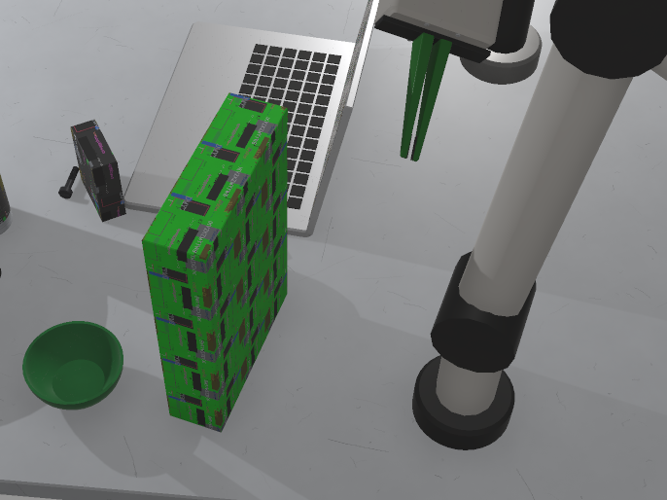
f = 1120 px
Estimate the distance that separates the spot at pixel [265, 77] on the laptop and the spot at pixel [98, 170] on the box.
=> 29.2 centimetres.
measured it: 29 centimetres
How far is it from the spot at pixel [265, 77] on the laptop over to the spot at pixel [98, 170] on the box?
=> 29 centimetres.
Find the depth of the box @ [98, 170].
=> 119 centimetres.
